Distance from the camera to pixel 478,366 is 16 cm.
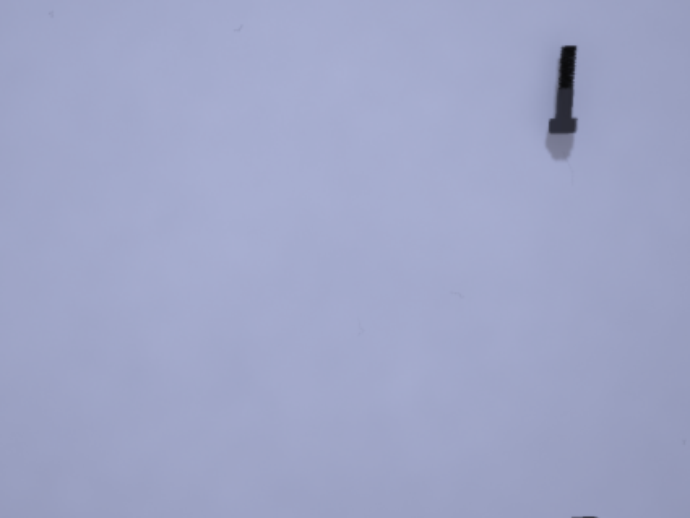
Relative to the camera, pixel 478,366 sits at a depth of 16 cm.
